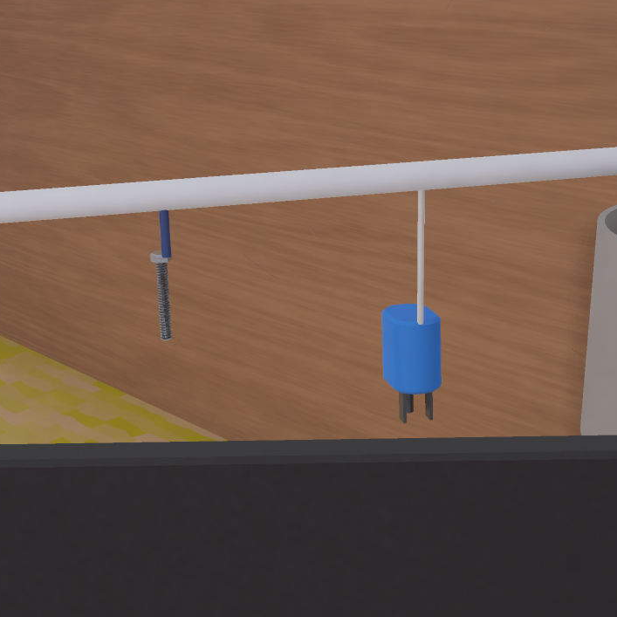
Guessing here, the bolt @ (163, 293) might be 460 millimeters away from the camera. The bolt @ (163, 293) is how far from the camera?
483 millimeters

